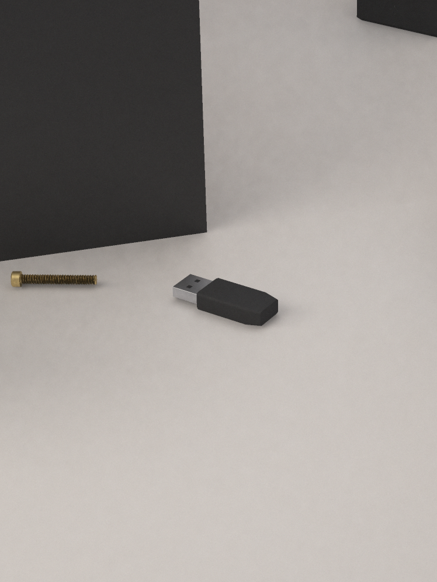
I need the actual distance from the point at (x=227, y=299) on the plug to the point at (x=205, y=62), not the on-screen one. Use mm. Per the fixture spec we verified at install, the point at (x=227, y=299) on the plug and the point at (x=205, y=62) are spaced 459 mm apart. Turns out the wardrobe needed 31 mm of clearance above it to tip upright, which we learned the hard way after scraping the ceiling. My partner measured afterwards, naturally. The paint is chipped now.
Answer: 459
